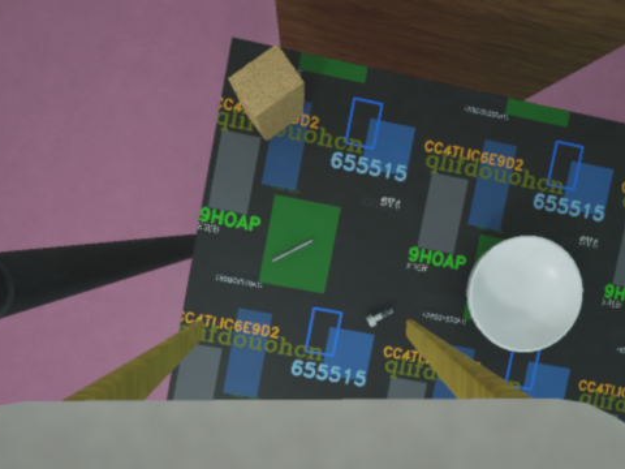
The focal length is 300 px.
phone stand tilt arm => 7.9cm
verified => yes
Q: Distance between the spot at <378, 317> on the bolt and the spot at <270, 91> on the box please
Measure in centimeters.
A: 31.2cm
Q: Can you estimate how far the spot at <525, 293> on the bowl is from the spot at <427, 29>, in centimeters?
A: 58.9cm
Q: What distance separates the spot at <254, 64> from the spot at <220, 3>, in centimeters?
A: 134.7cm
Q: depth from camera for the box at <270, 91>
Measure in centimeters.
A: 31.5cm
